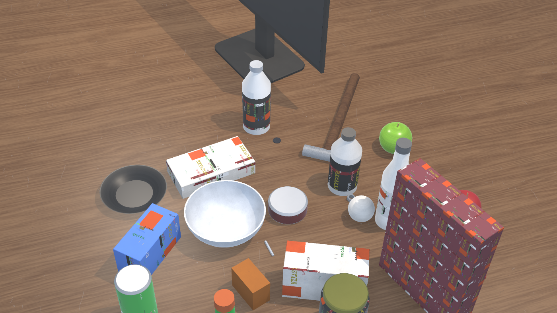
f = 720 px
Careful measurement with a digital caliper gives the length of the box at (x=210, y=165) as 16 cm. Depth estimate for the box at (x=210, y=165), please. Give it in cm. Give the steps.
True size = 16.0 cm (as stated)
Opposite edges: (172, 180), (249, 152)
Size in pixels = sqrt((249 - 172)^2 + (180 - 152)^2) = 82 px
Depth = focal length * true size / size in pixels = 720 * 16.0 / 82 = 140.5 cm
